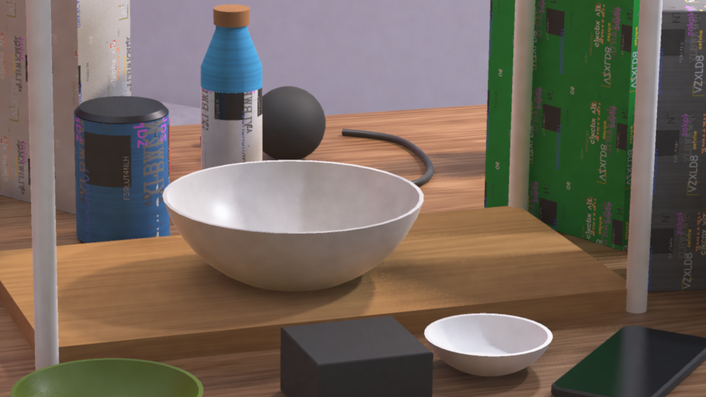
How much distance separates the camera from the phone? 169 cm
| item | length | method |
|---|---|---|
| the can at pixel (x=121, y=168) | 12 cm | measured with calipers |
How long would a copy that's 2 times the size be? 24 cm
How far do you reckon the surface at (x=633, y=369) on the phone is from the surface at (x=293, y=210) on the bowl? 36 cm
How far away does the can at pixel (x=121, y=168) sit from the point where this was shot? 200 cm
